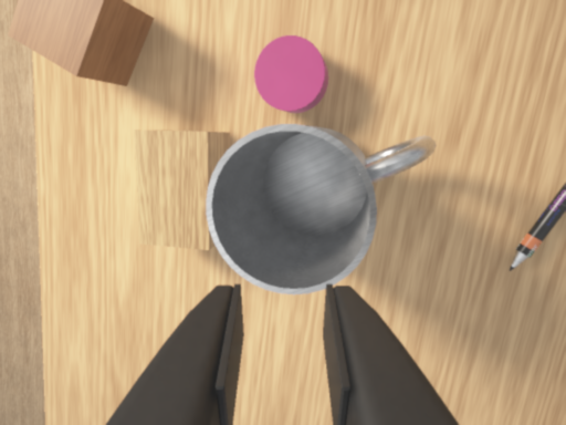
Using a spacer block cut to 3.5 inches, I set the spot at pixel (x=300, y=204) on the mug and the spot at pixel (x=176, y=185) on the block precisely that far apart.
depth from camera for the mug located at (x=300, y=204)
It's 11.1 inches away.
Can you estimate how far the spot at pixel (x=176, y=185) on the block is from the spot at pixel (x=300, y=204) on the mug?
The answer is 3.5 inches.
